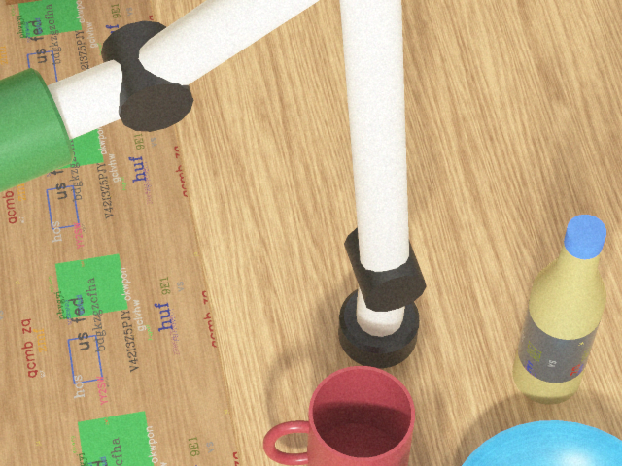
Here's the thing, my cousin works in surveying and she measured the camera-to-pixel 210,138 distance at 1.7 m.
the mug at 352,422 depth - 1.5 m
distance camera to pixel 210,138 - 1.7 m
